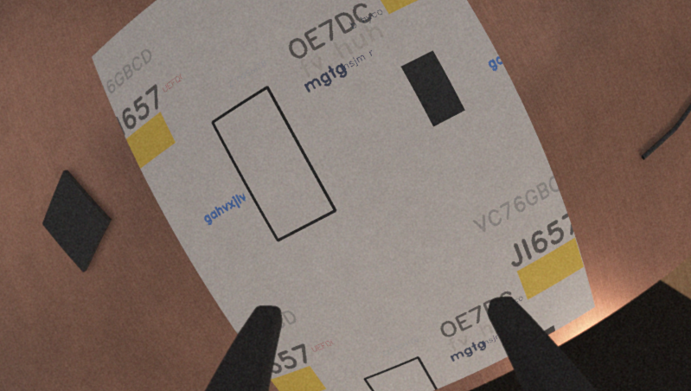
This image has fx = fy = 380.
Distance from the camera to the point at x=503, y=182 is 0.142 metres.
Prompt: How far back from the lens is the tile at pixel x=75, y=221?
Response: approx. 0.159 metres

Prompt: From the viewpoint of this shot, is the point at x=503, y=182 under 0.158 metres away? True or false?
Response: true

